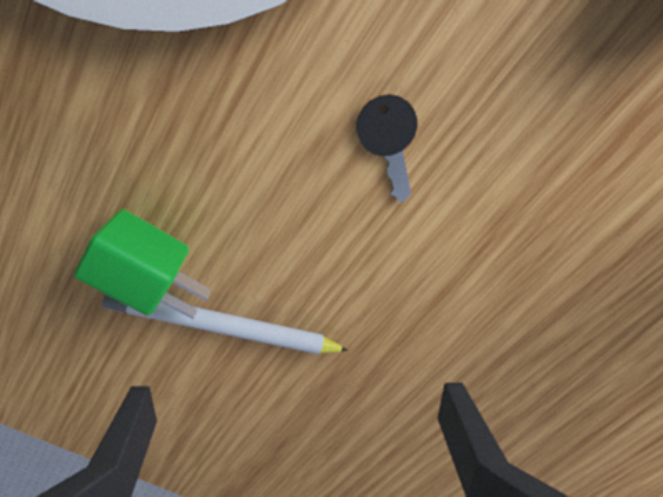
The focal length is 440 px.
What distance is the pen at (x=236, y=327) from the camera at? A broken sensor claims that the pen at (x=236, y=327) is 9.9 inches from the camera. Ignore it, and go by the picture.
Approximately 8.6 inches.
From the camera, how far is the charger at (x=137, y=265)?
6.9 inches, roughly.
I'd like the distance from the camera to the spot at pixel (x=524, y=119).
That's 7.4 inches.
